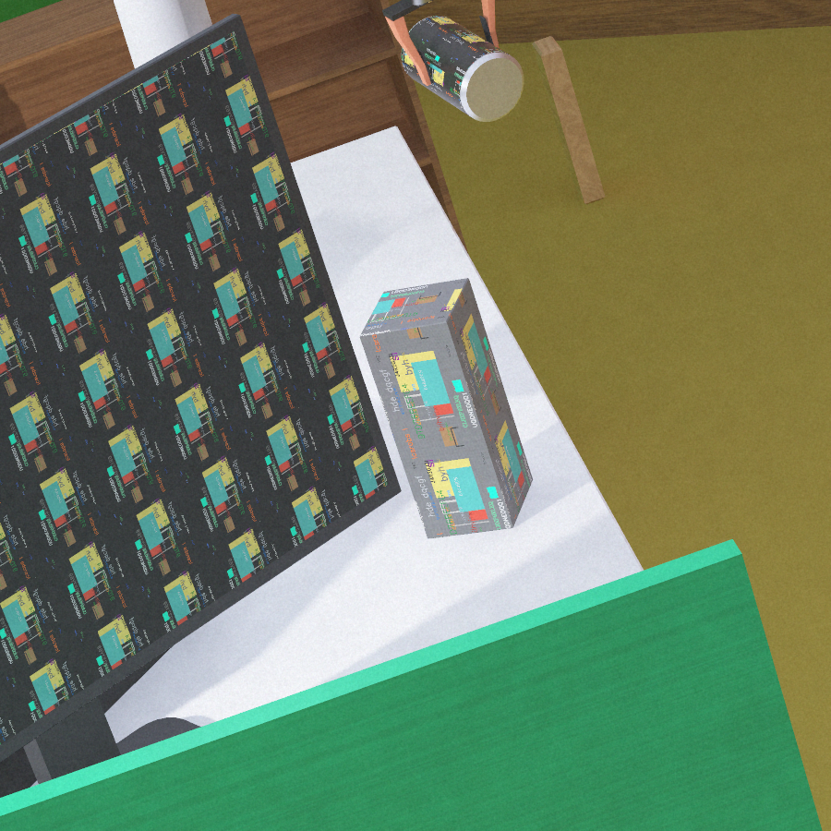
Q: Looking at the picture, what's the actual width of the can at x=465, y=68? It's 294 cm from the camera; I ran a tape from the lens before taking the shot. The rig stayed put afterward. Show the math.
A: Distance from the camera = 294.0 cm (given)
Opposite edges: (442, 98), (482, 38)
Span in pixels = √((482 − 442)² + (98 − 38)²) = 72 px
Focal length ≈ 3230 px
Physical span = distance from the camera × span in pixels ÷ focal length = 294.0 × 72 ÷ 3230 = 6.6 cm
